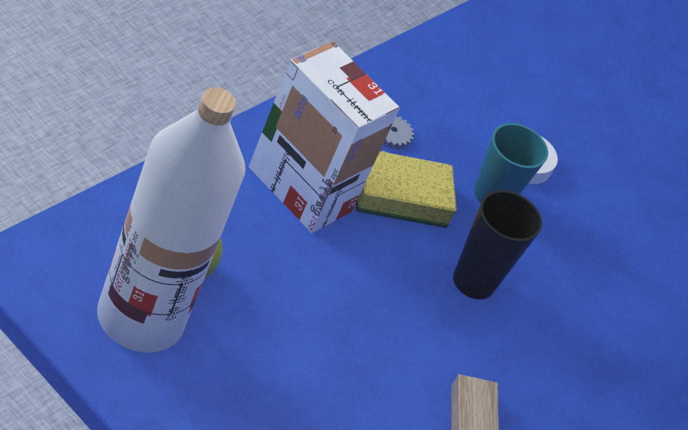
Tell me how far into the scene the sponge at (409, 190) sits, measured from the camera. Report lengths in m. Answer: 2 metres
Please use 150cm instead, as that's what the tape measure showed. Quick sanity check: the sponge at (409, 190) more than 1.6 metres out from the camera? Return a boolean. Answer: False
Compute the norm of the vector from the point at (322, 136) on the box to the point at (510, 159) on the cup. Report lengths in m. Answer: 0.21 metres
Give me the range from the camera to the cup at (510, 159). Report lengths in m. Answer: 1.55 metres
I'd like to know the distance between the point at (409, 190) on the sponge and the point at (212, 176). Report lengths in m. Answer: 0.32 metres
